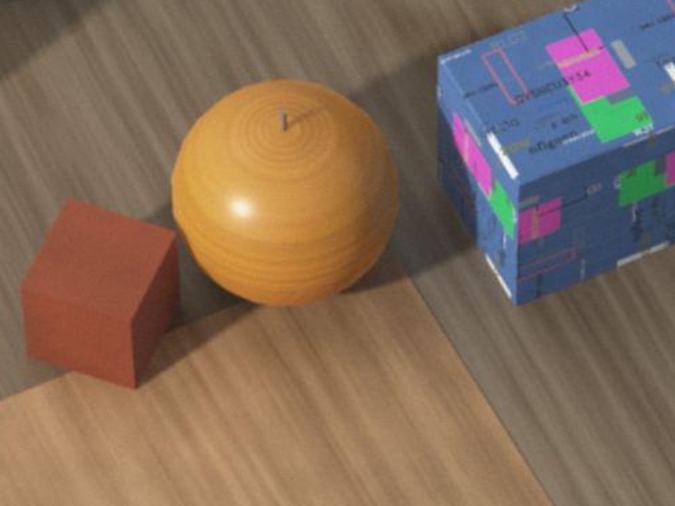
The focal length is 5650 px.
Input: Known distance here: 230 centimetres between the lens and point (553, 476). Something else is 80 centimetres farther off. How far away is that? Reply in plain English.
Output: That comes to 310 centimetres.
